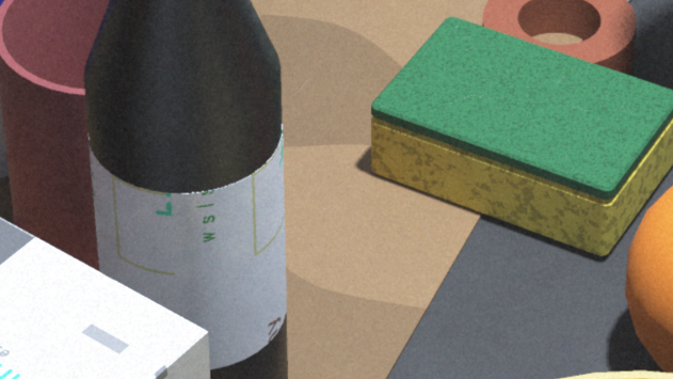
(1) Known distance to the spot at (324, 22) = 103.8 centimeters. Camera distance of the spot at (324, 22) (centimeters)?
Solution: 103.8
